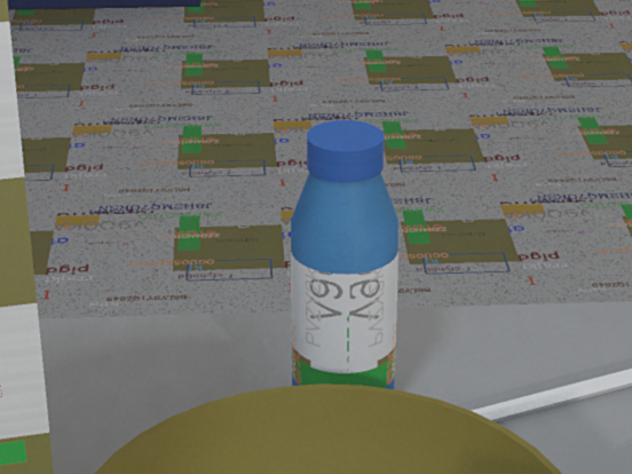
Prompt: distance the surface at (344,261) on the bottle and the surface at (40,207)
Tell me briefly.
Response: ~197.2 centimeters

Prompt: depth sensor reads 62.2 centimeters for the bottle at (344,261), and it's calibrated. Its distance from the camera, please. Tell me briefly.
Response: 62.2 centimeters.

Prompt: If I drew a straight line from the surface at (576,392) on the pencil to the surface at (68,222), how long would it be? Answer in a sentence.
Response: It comes to 189.2 centimeters.

